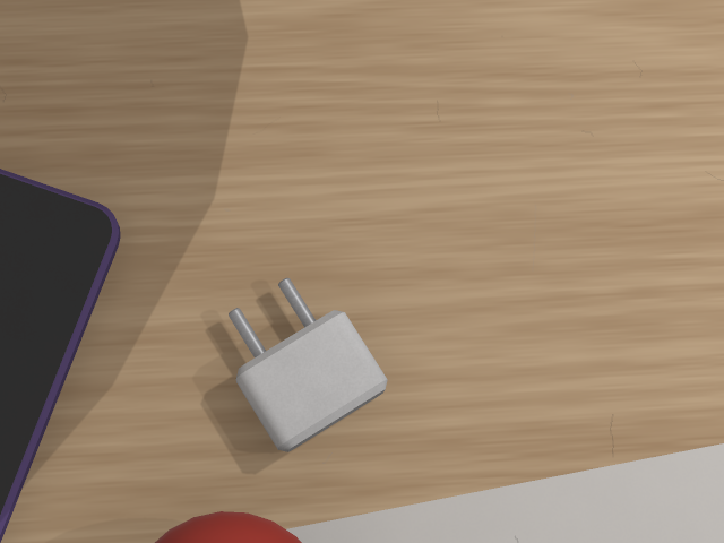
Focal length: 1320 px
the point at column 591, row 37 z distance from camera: 46.5 centimetres
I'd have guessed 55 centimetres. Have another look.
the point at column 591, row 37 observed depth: 46.5 centimetres
